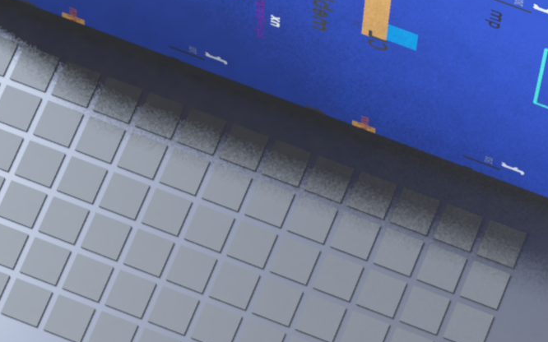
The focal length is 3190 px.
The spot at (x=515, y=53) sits 121 centimeters from the camera.
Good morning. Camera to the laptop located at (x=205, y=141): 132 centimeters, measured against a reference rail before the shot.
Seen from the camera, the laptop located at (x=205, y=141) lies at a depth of 132 centimeters.
